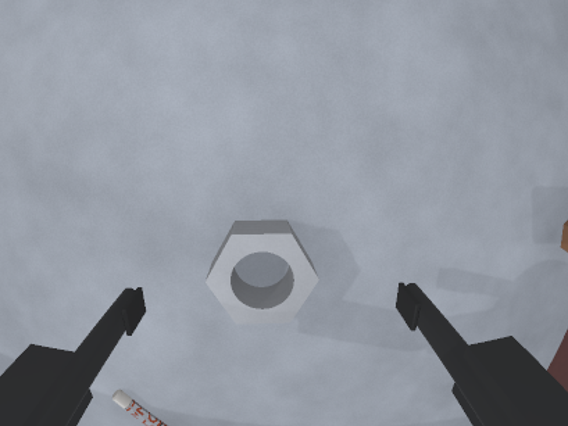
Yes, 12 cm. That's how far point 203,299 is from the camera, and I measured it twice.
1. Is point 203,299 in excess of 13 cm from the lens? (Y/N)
N
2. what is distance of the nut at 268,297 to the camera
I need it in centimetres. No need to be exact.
11
